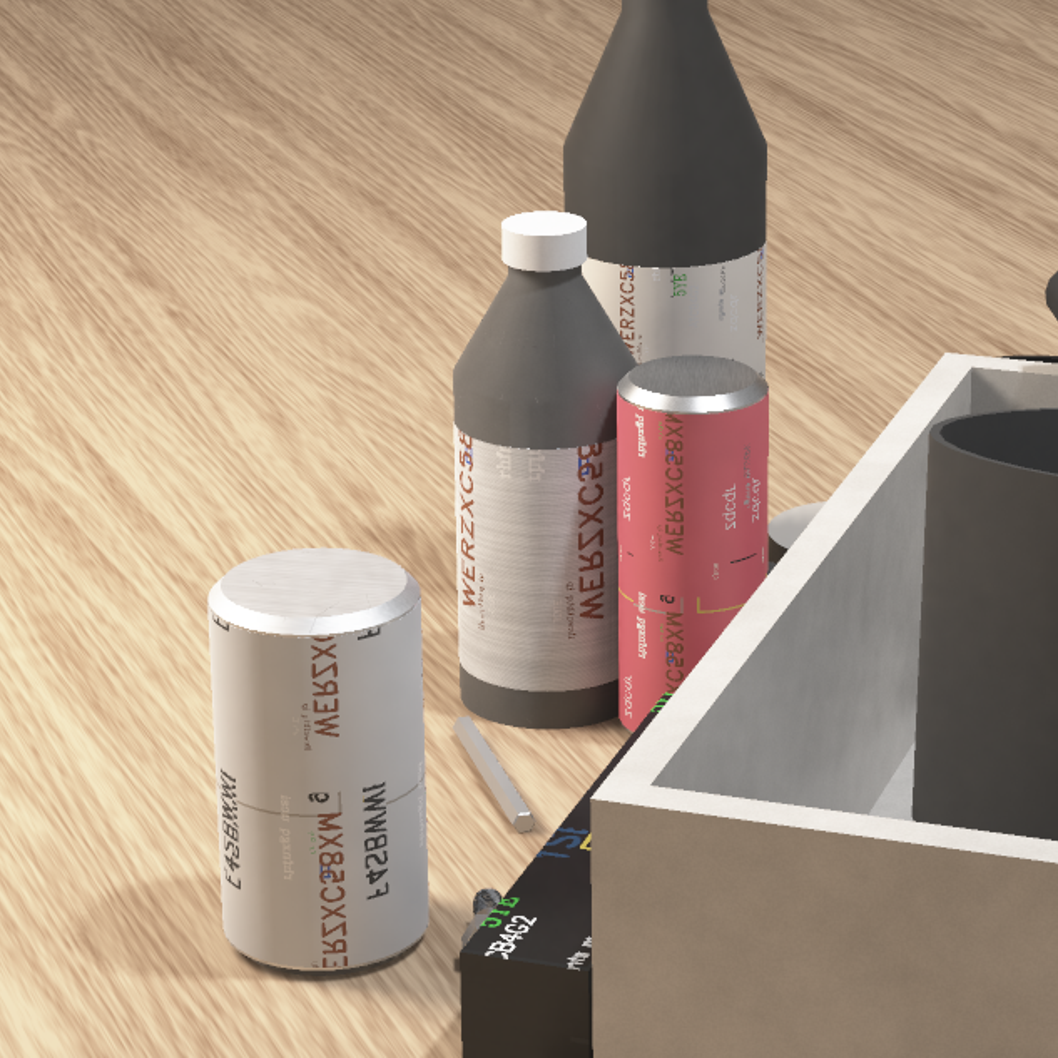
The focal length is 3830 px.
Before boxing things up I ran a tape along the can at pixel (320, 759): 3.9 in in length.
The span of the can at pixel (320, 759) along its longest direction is 3.9 in.
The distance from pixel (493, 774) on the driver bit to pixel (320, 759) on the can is 4.7 in.
